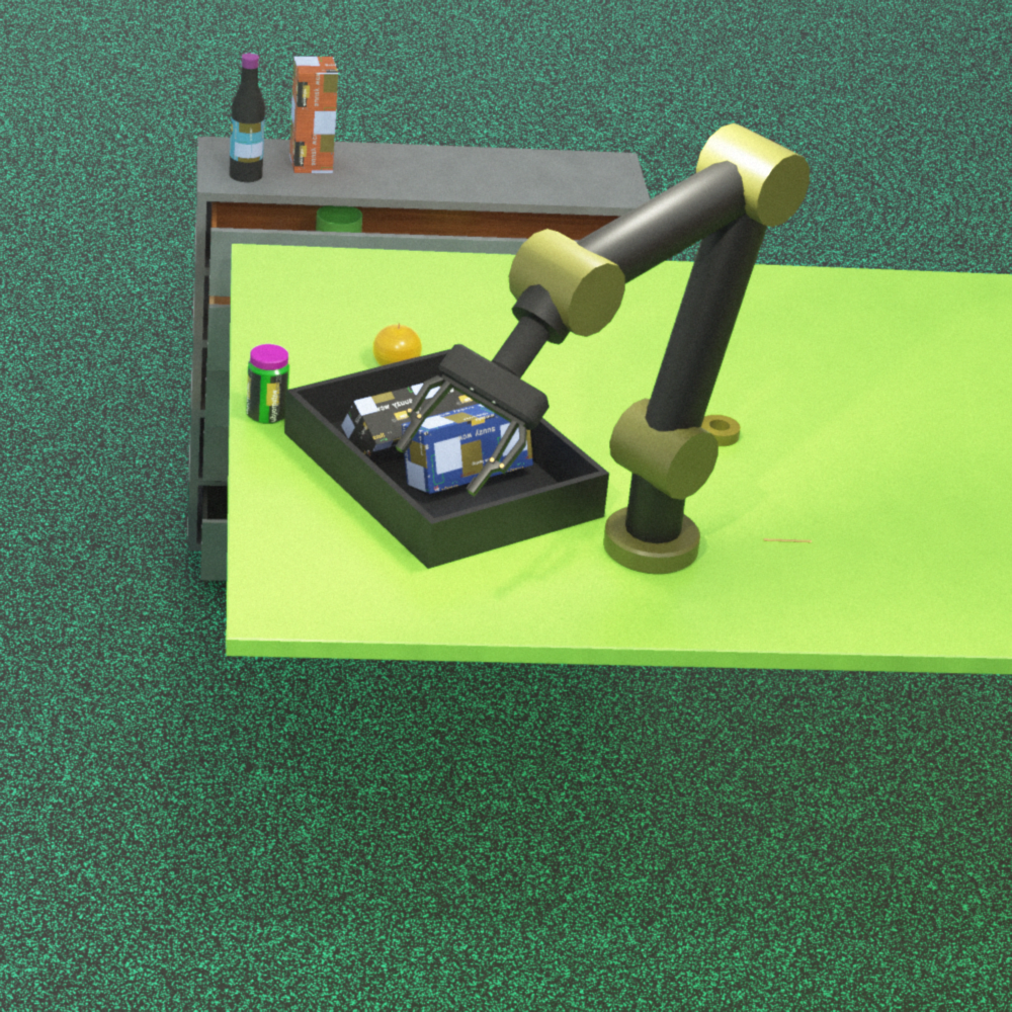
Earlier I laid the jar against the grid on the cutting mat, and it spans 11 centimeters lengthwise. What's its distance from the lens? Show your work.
Actual size ≈ 11.0 cm (given)
Opposite edges: (265, 423), (270, 344)
Apparent size = √((270 − 265)² + (423 − 344)²) = 79 px
Focal length ≈ 2810 px
Depth = focal length × actual size ÷ apparent size = 2810 × 11.0 ÷ 79 = 391.3 cm
